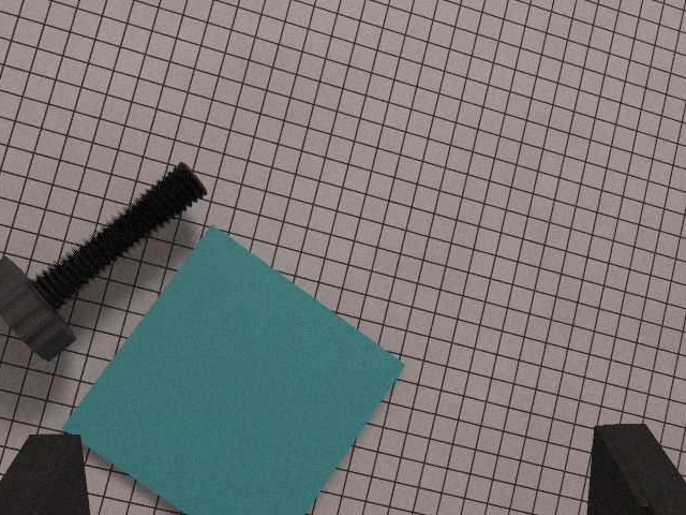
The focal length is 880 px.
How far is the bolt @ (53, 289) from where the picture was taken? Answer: 30.5 centimetres.
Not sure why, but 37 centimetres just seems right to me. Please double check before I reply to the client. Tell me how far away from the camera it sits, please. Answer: 30.5 centimetres.
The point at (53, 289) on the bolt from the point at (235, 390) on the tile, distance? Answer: 7.7 centimetres.
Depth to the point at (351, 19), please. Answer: 35.9 centimetres.
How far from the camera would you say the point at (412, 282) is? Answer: 35.5 centimetres.
